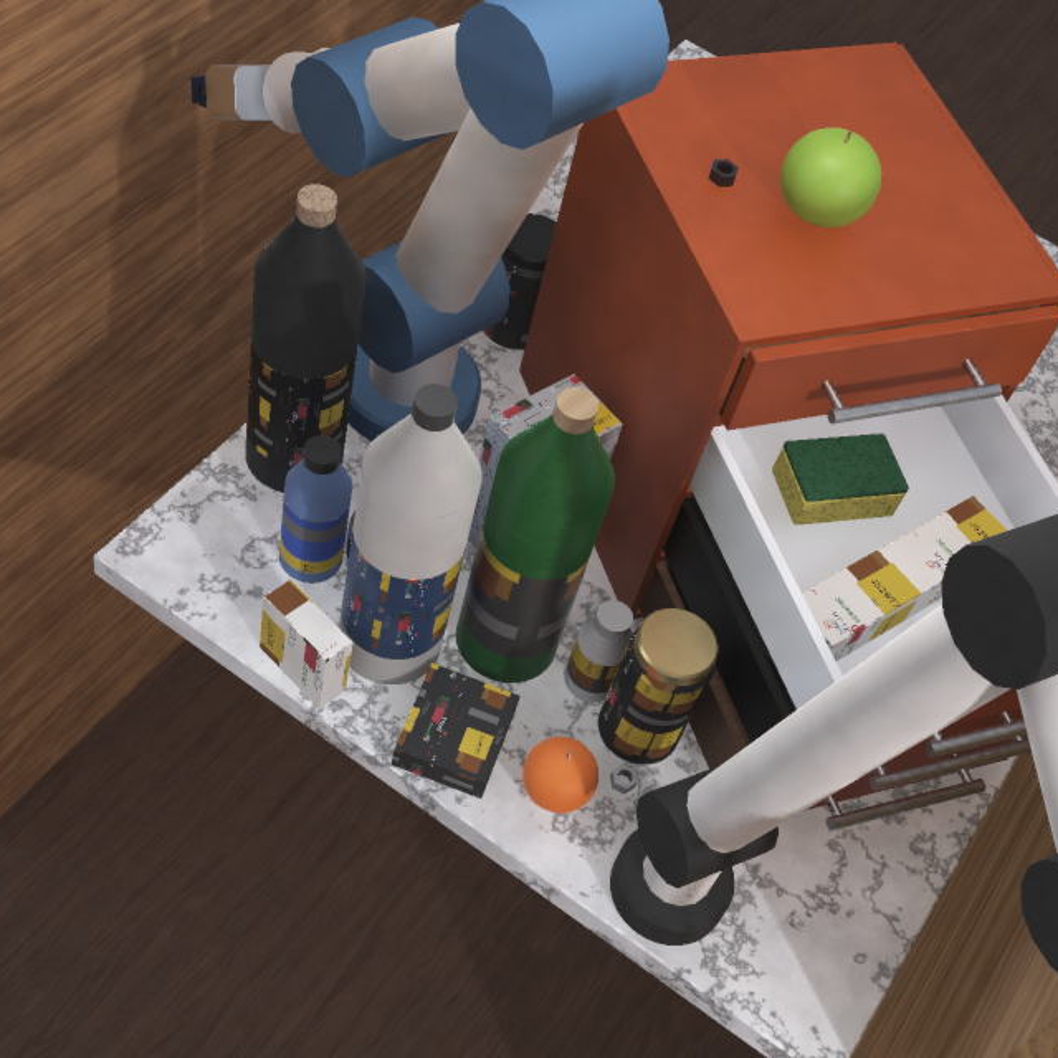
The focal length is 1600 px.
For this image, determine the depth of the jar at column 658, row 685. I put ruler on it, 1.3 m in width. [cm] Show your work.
1.3 m can't be right, so I'll go by the picture.
Physical size ~ 6.6 cm
Edges: (618, 666), (695, 705)
Size in pixels = sqrt((695 - 618)**2 + (705 - 666)**2) = 86 px
Depth = focal length * physical size / size in pixels = 1600 * 6.6 / 86 = 122.8 cm
